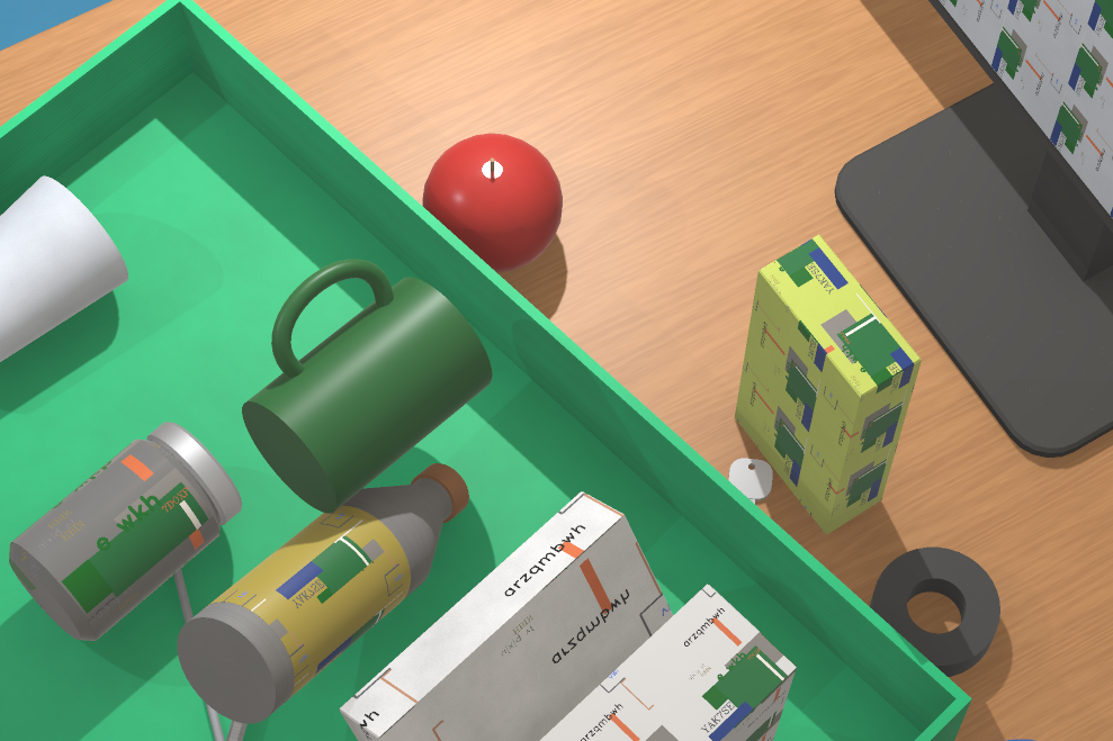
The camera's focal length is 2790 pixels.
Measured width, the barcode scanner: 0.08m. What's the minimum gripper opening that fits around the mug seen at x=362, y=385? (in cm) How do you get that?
Distance from the camera ≈ 144.6 cm
Edges: (257, 447), (442, 295)
Size in the image = √((442 − 257)² + (447 − 295)²) = 239 px
True size = distance from the camera × size in the image / focal length = 144.6 × 239 / 2790 = 12.4 cm
